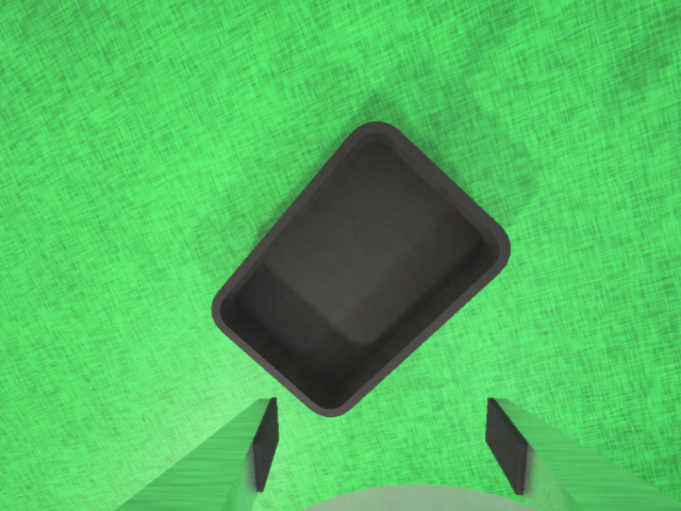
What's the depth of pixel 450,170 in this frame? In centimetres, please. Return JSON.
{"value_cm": 19.5}

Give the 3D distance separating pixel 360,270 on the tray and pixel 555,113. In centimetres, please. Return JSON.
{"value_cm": 15.2}

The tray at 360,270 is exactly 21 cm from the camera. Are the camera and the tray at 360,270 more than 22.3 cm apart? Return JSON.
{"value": false}

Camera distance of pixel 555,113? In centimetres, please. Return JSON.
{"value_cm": 18.3}

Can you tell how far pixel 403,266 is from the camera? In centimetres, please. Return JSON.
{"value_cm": 20.6}

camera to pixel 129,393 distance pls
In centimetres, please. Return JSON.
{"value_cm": 25.3}

